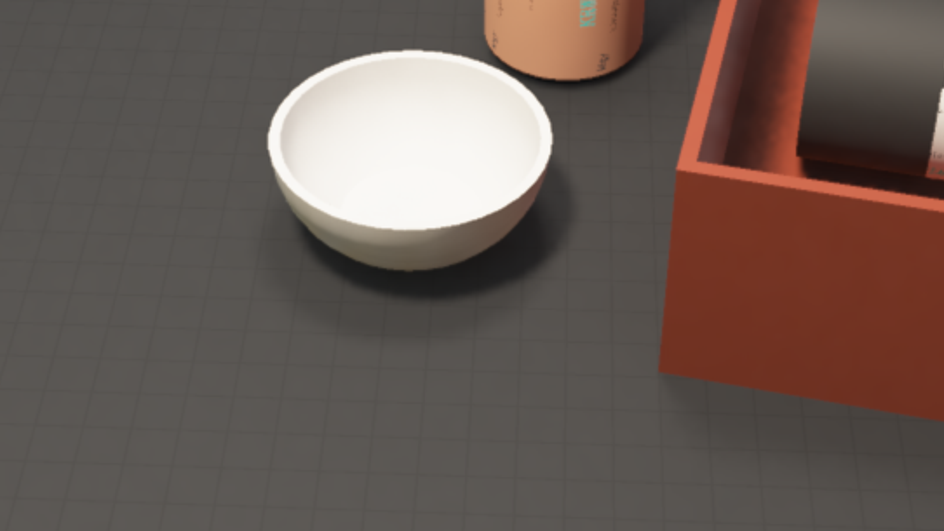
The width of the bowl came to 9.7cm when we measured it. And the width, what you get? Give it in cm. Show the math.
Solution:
True span ≈ 9.7 cm (your figure)
No estimate is needed, so the answer is 9.7 cm.
